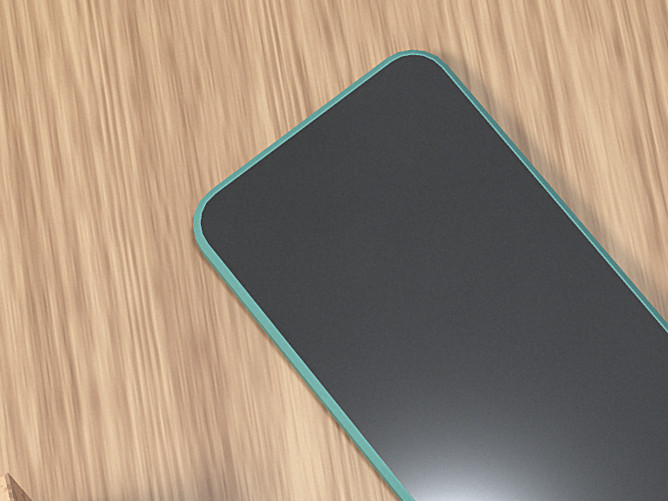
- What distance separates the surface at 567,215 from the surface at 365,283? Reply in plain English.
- Around 53 mm, point to point.
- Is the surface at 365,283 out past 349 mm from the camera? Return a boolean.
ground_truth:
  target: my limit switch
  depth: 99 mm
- True
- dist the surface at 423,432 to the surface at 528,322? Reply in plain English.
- Roughly 37 mm.
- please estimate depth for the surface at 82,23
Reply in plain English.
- Somewhere near 569 mm.
